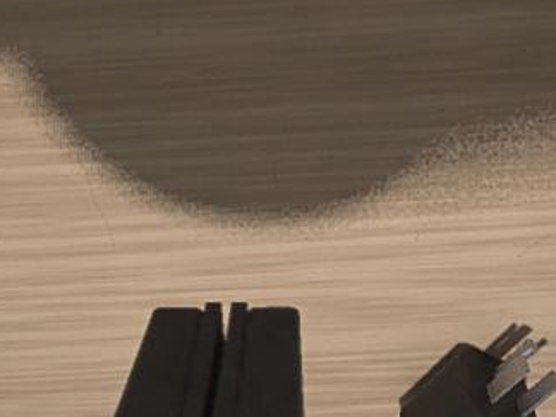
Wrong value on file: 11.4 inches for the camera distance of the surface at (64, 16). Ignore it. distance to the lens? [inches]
Roughly 7.4 inches from the viewpoint.
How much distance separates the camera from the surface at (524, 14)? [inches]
That's 7.1 inches.
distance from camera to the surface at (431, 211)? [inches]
It's roughly 8.5 inches from the lens.
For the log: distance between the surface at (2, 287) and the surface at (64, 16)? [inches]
About 3.9 inches.
